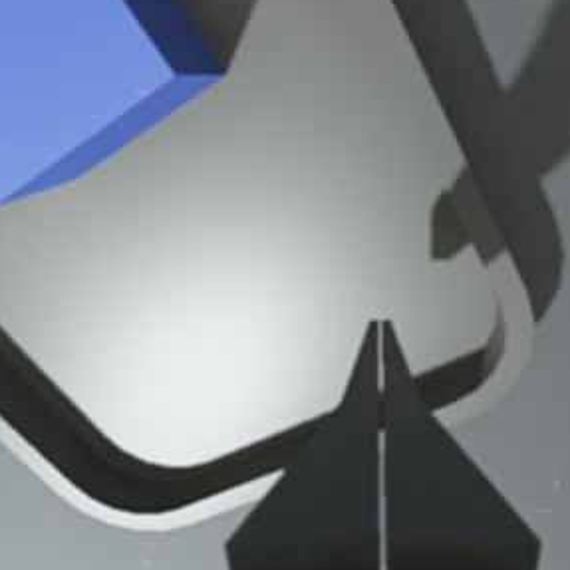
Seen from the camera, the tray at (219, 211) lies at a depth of 14.3 centimeters.
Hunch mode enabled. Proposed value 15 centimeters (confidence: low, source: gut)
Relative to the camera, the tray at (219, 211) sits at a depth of 14.3 centimeters.
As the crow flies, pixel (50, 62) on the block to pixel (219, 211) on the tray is 5.5 centimeters.
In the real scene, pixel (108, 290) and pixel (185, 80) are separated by 8.4 centimeters, point to point.
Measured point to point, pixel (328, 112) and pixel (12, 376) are 15.1 centimeters apart.
